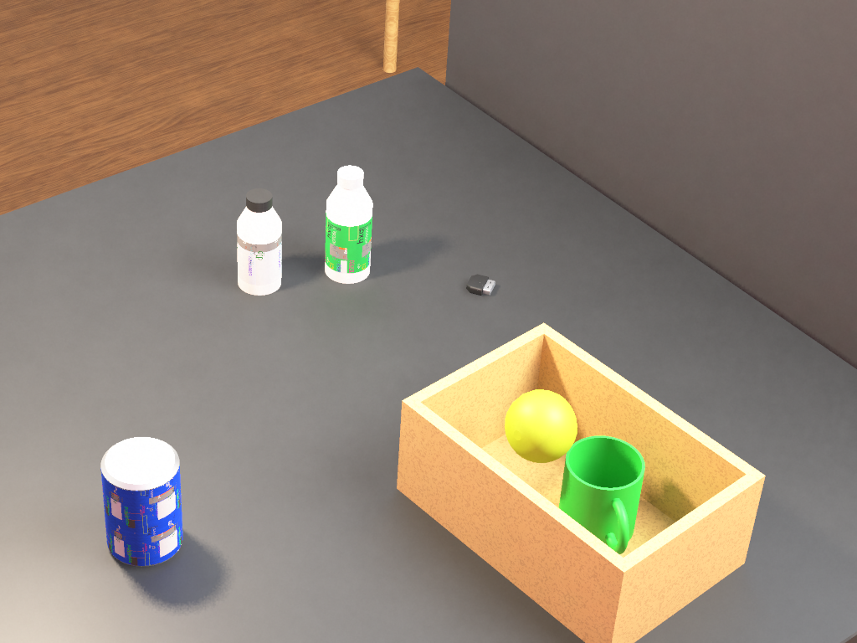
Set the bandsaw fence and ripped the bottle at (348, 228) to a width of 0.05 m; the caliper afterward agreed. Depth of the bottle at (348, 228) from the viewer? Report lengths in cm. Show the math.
Actual size = 5.0 cm (your figure)
Opposite edges: (325, 224), (370, 225)
Apparent size = sqrt((370 - 325)**2 + (225 - 224)**2) = 45 px
Focal length ~ 1760 px
Distance = focal length * actual size / apparent size = 1760 * 5.0 / 45 = 195.6 cm
